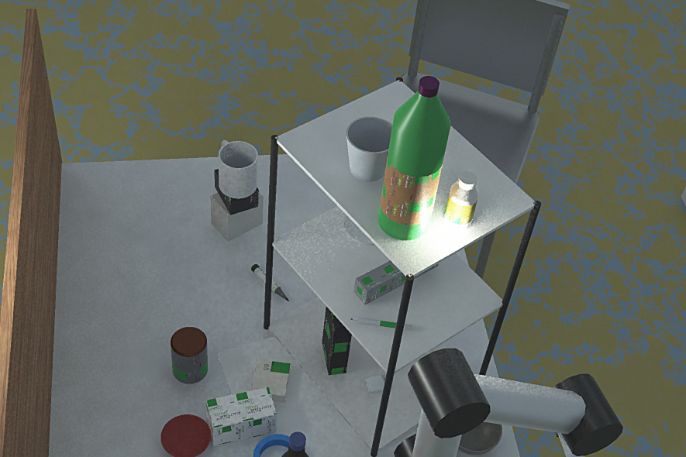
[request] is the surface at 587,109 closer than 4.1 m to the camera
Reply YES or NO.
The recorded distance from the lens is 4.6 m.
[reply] NO
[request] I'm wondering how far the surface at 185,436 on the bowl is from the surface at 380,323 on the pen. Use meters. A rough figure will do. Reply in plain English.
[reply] I get 0.6 m.
